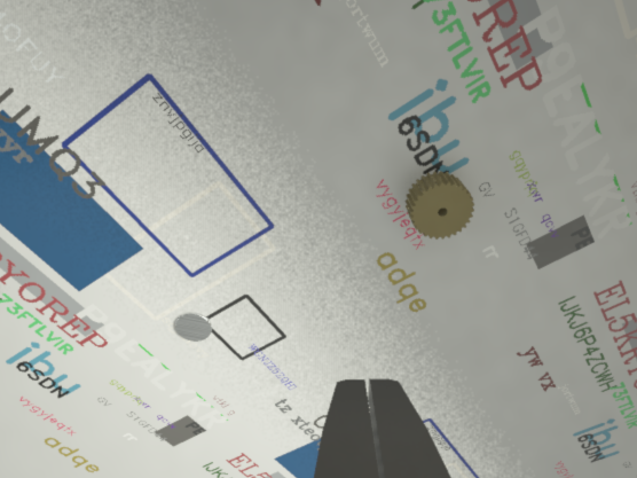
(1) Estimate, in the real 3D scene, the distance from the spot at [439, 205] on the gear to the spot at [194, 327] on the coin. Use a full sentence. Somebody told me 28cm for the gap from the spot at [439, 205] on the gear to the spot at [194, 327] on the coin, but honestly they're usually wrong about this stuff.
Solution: The vector from the spot at [439, 205] on the gear to the spot at [194, 327] on the coin has a length of 18.5cm.
